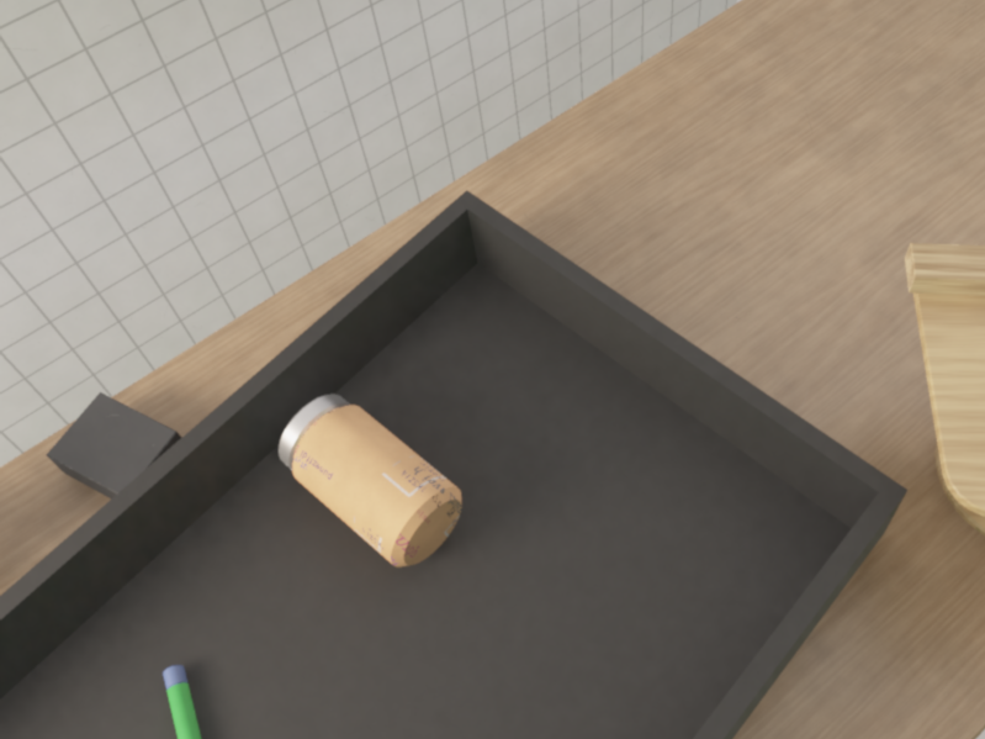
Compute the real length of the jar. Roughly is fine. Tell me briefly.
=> Around 5 inches long.
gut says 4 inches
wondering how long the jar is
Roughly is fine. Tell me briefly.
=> 5 inches end to end.
